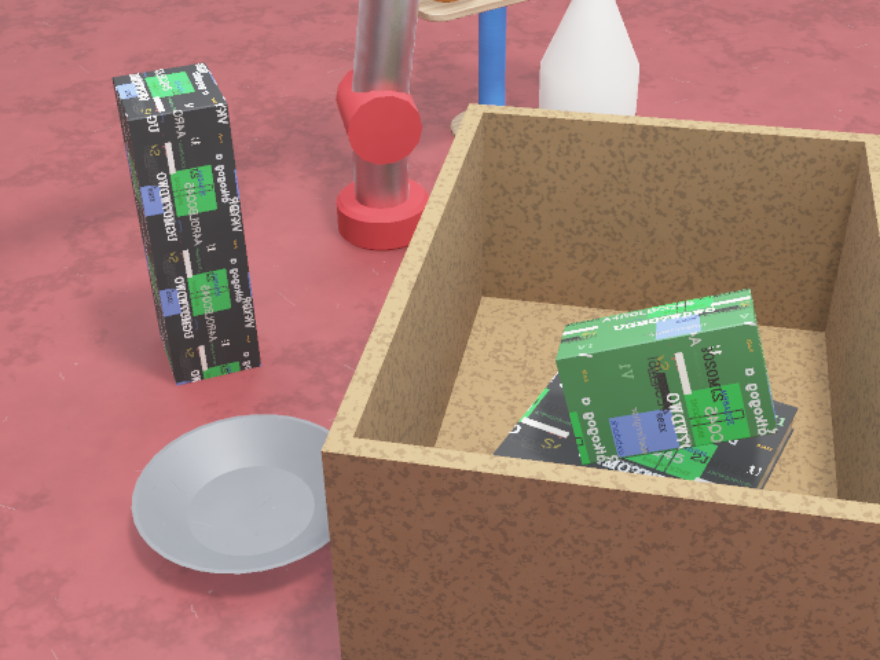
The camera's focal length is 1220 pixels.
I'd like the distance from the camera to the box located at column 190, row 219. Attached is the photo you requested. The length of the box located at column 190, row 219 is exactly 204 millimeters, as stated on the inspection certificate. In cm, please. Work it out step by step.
Real size = 20.4 cm, as given
Opposite edges: (165, 68), (222, 374)
Size in pixels = √((222 - 165)² + (374 - 68)²) = 311 px
Distance from the camera = focal length · real size / size in pixels = 1220 · 20.4 / 311 = 80.0 cm
